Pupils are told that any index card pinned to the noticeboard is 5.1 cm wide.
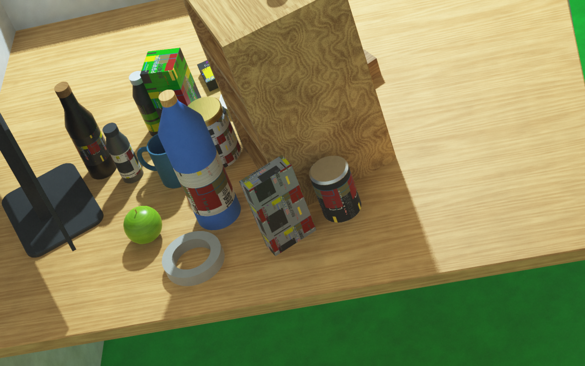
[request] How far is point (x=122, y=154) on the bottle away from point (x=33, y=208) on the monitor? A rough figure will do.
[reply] 21 cm
